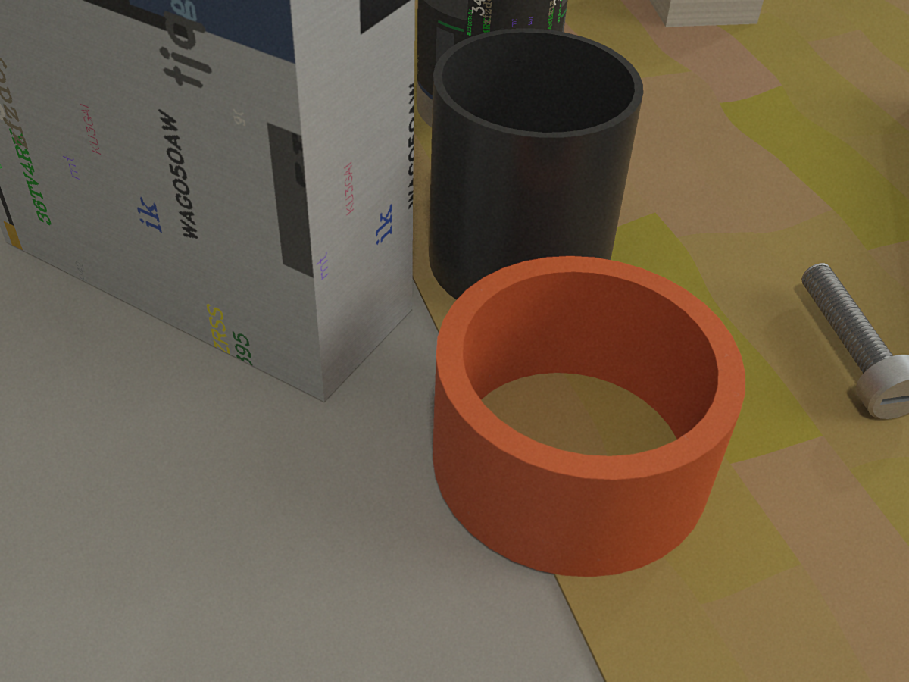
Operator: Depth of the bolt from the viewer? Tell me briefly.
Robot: It's about 0.348 m away.
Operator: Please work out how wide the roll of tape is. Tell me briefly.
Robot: Something like 0.087 m.
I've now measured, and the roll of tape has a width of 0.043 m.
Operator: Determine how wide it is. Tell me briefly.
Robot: No need to estimate: it's 0.043 m.
